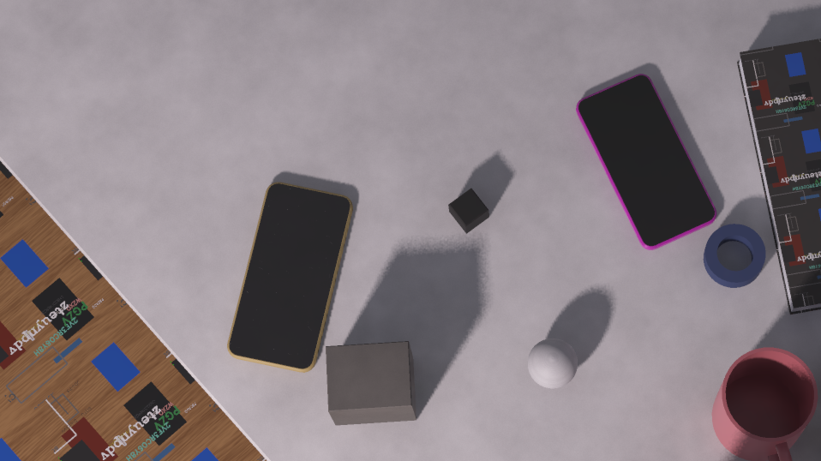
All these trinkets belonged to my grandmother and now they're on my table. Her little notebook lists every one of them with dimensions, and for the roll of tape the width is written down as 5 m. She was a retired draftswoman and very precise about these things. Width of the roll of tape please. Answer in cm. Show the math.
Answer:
5 m can't be right, so I'll go by the picture.
Depth ≈ 182.3 cm
Opposite edges: (706, 244), (761, 266)
Size in the image = sqrt((761 - 706)^2 + (266 - 244)^2) = 59 px
Focal length ≈ 2110 px
Physical size = depth * size in the image / focal length = 182.3 * 59 / 2110 = 5.1 cm
